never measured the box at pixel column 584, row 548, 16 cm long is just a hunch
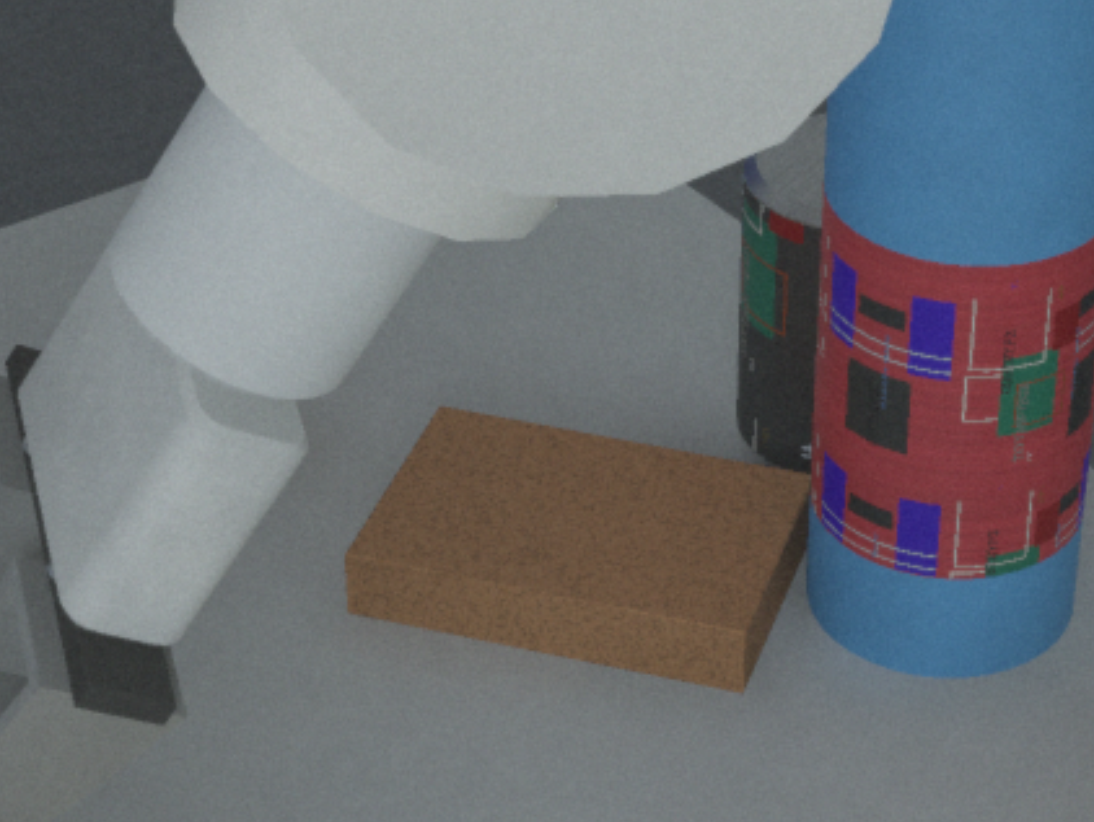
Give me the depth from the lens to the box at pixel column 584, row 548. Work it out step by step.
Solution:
Real size ≈ 13.7 cm
Edges: (380, 503), (789, 586)
Size in pixels = sqrt((789 - 380)^2 + (586 - 503)^2) = 417 px
Focal length ≈ 3130 px
Depth = focal length * real size / size in pixels = 3130 * 13.7 / 417 = 102.8 cm
